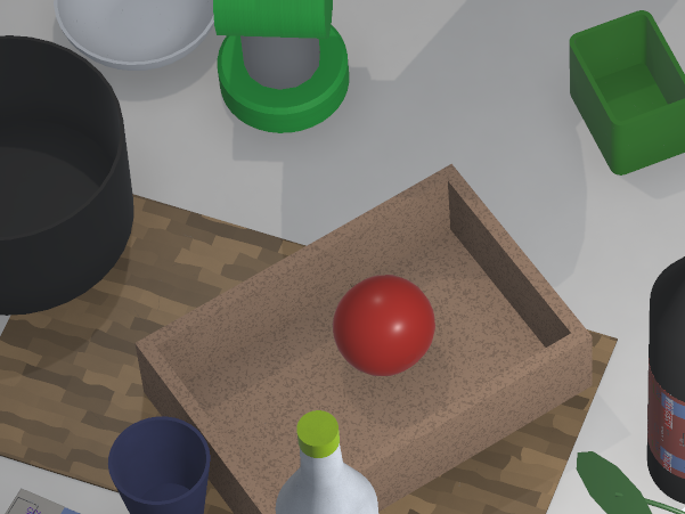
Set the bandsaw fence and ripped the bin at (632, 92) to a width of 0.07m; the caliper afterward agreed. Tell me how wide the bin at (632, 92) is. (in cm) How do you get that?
Actual size = 7.0 cm (your figure)
No estimate is needed, so the answer is 7.0 cm.
